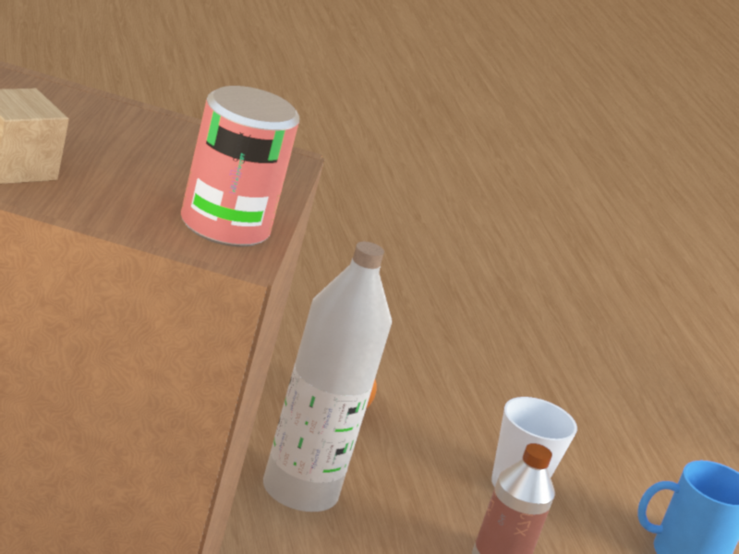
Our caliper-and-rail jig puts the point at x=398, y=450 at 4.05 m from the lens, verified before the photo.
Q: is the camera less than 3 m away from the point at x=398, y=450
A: No.
